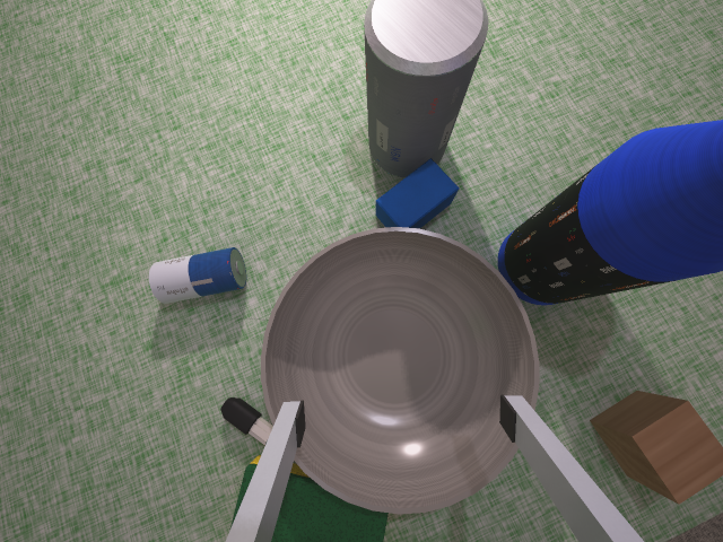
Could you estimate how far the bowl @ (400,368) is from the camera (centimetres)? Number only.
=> 25.8
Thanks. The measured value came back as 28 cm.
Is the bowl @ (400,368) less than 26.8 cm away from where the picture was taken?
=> No.
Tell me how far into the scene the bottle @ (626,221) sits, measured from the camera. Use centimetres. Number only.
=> 15.1
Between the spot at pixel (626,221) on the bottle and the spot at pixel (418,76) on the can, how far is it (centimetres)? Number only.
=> 12.9
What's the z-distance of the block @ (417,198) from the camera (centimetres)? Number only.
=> 27.5
